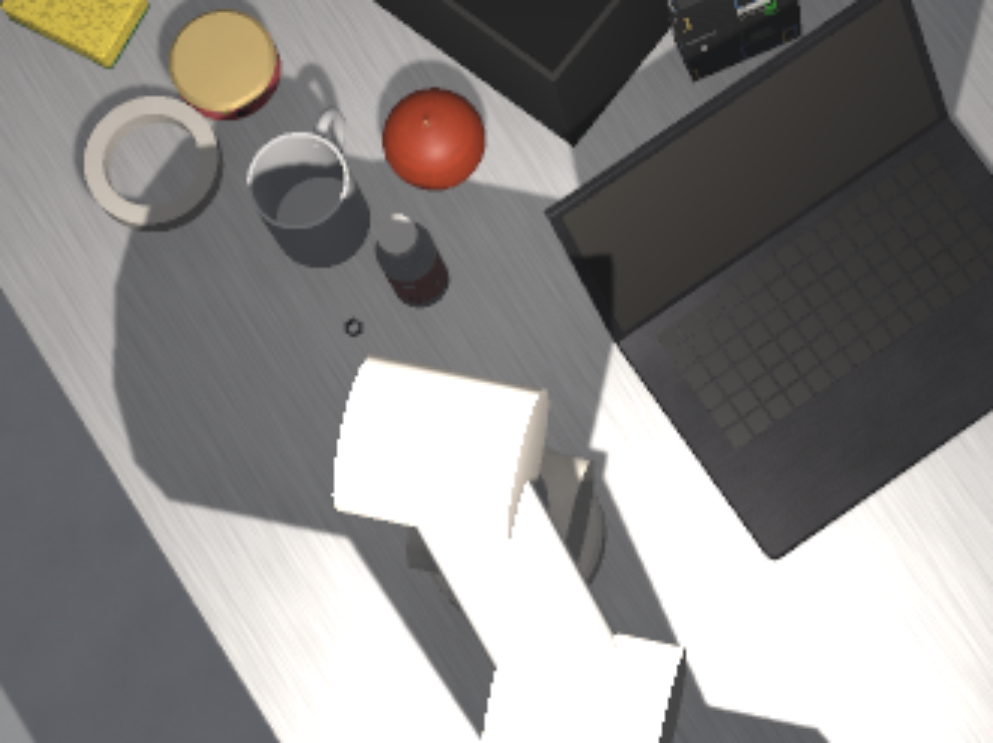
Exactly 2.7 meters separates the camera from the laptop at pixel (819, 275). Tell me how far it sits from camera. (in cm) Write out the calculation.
Distance = 270.0 cm (your figure)
Answer: 270.0 cm
